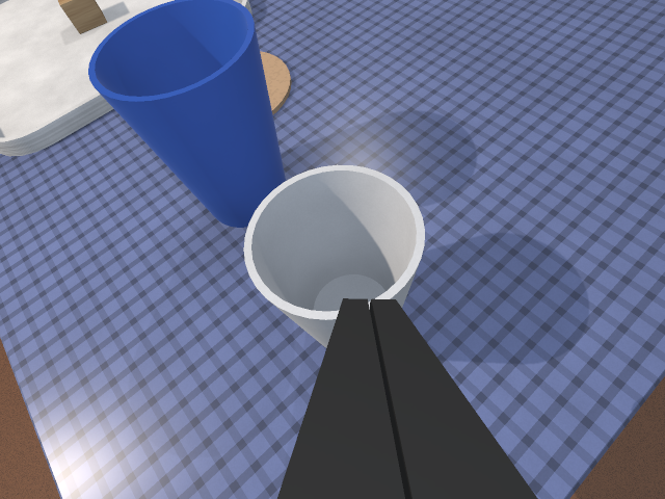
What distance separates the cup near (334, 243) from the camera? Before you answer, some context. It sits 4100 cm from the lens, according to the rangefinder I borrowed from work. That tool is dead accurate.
It looks closer to 20.1 cm, so I'd double-check that 4100 cm.
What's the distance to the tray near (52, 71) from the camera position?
38 cm
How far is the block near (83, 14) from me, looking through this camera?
39.8 cm
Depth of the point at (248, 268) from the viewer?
14.7 cm
